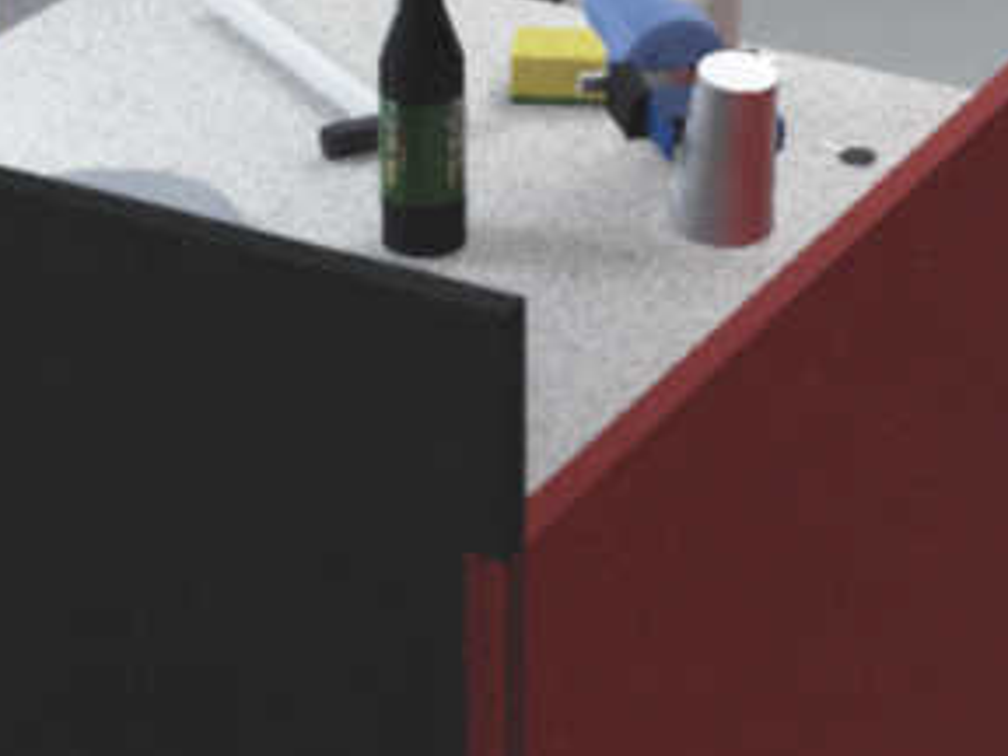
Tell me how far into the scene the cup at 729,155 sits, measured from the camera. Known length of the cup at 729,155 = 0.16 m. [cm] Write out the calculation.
Actual size = 16.0 cm (given)
Edge pixels: (721, 54), (721, 246)
Size in the image = 246 − 54 = 192 px
Focal length ≈ 3660 px
Distance = focal length × actual size / size in the image = 3660 × 16.0 / 192 = 305.0 cm
